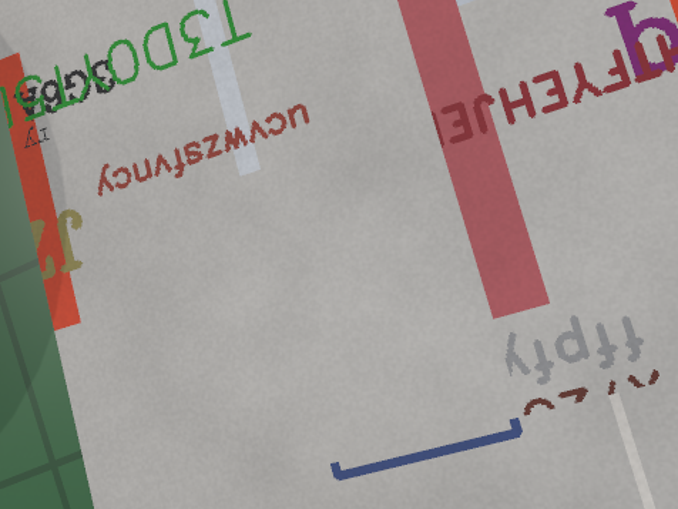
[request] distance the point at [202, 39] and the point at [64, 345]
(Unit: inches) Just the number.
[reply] 2.4
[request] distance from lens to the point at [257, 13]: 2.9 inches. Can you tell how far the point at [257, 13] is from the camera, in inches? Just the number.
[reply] 2.9
